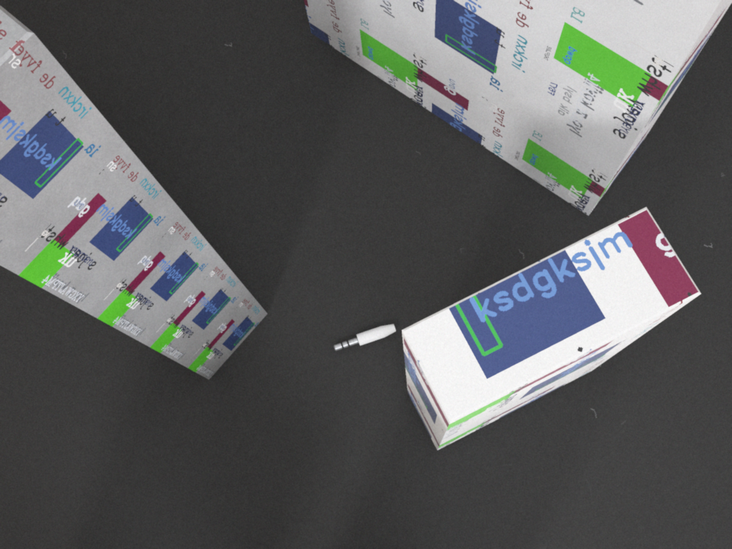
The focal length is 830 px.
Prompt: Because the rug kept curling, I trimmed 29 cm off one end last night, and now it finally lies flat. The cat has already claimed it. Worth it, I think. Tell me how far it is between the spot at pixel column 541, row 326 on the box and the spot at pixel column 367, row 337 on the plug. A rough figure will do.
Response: ~19 cm

